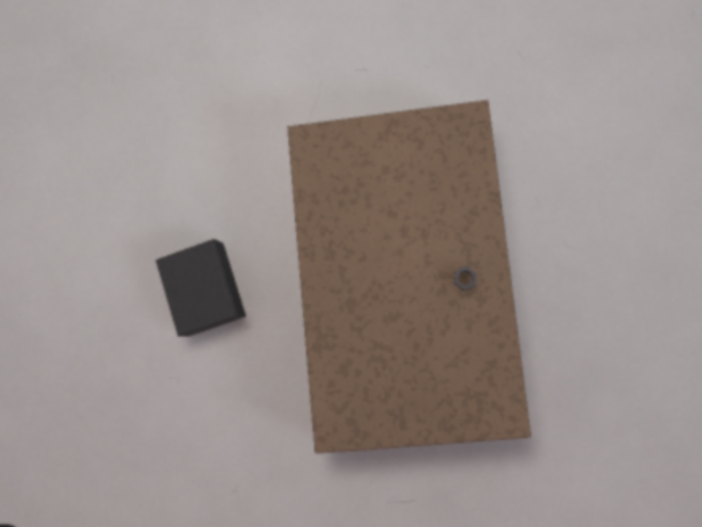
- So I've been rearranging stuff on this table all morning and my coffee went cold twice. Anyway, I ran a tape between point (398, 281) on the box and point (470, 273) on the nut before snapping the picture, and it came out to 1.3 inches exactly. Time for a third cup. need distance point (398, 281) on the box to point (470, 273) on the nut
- 1.3 inches.
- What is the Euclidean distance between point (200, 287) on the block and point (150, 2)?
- 6.7 inches.
